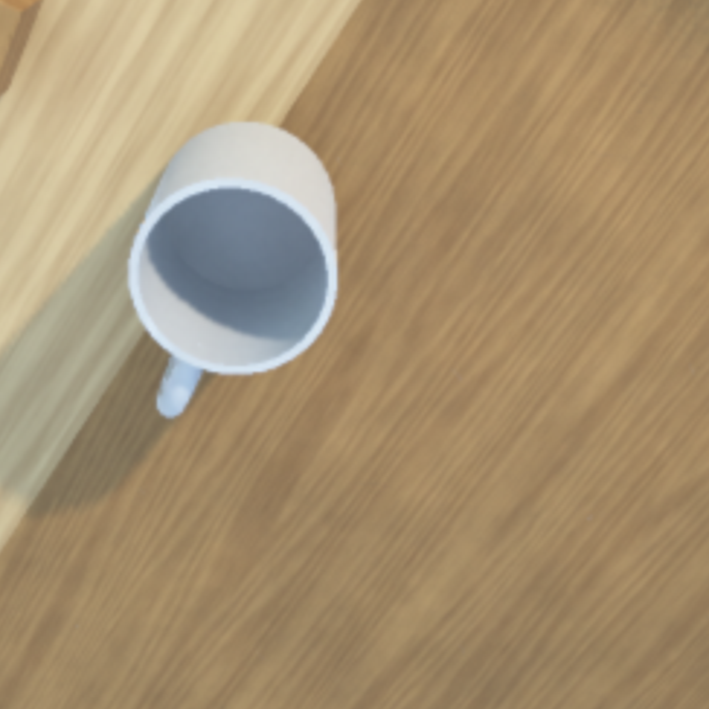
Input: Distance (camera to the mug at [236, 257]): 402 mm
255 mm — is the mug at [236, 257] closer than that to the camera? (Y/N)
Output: N
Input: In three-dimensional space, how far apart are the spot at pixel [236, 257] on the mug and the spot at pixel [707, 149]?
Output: 159 mm
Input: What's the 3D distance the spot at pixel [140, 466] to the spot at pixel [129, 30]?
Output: 159 mm
